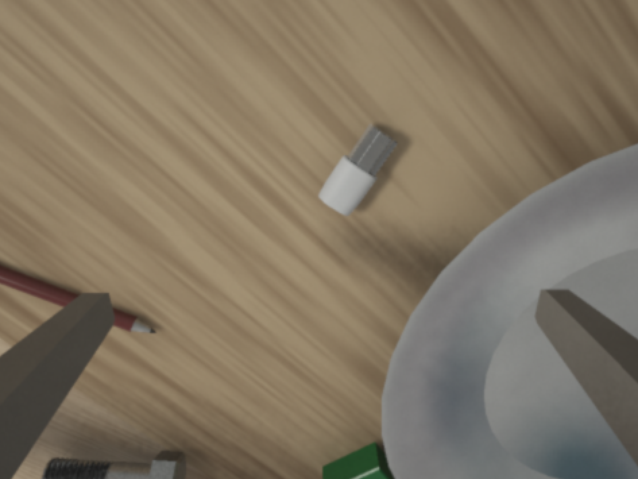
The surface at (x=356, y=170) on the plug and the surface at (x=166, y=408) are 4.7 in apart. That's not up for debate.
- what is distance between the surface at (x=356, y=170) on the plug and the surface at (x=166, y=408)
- From the surface at (x=356, y=170) on the plug to the surface at (x=166, y=408) it is 4.7 in.
